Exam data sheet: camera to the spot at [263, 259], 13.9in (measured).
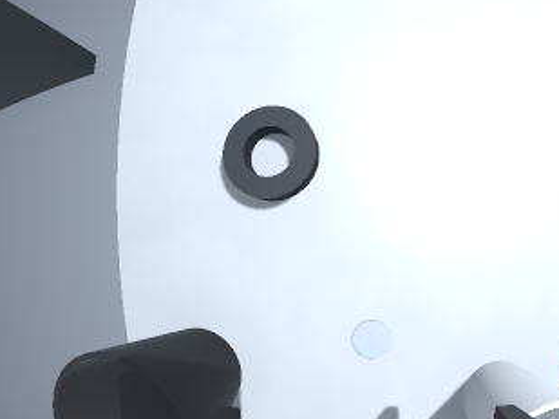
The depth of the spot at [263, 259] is 13.9in.
